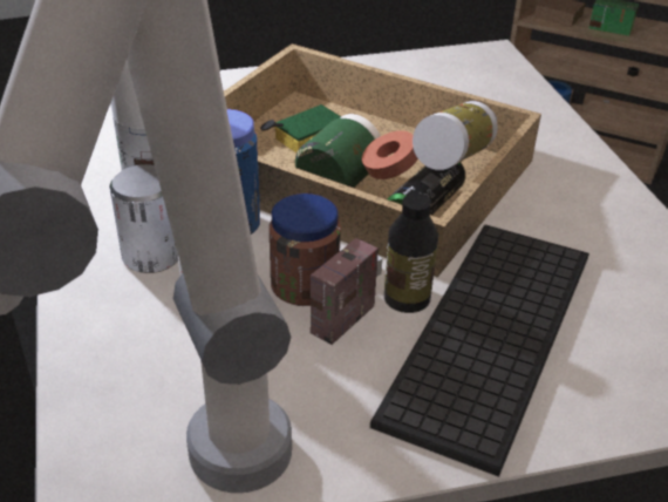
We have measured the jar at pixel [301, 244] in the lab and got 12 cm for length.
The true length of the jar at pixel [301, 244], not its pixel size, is 12 cm.
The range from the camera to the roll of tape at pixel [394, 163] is 103.4 cm.
